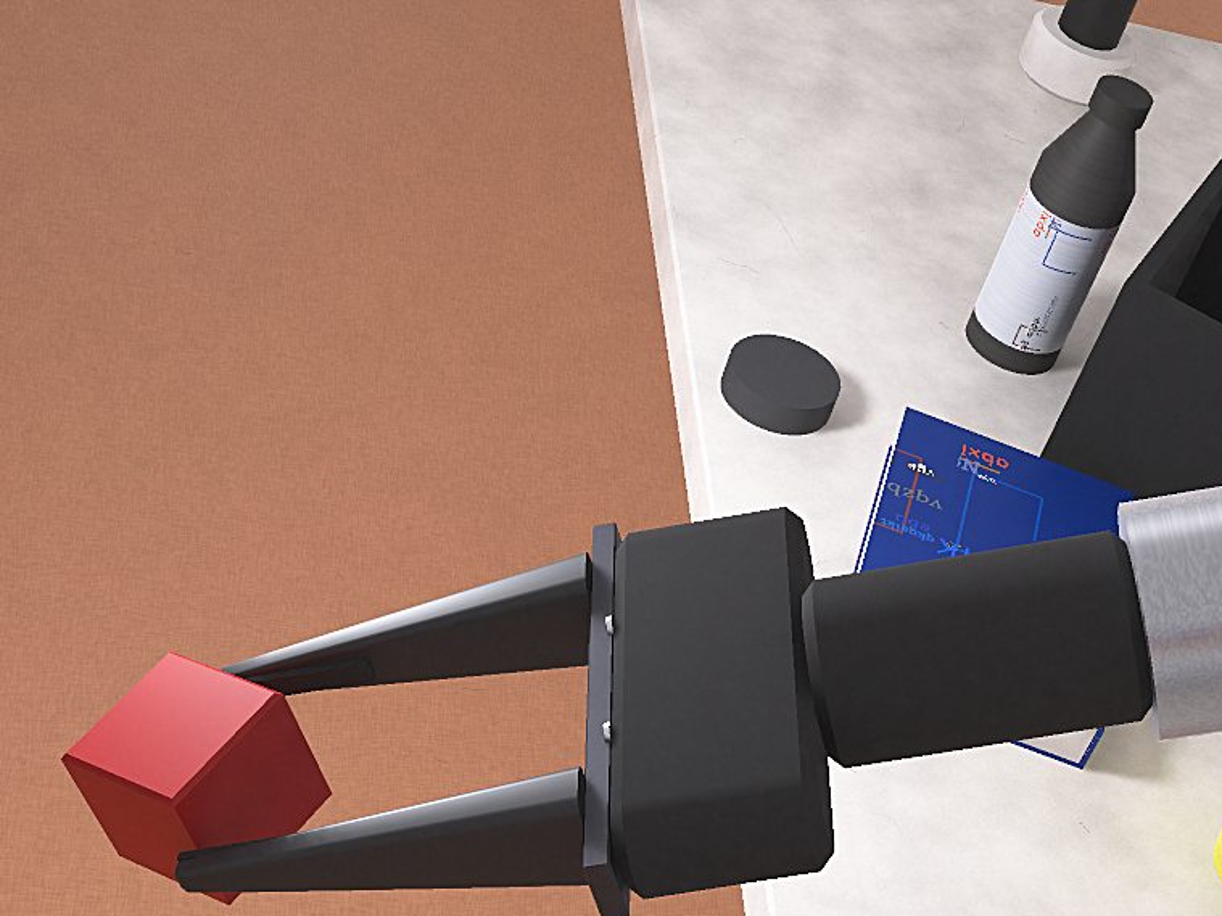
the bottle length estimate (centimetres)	17
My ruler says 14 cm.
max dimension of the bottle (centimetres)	14
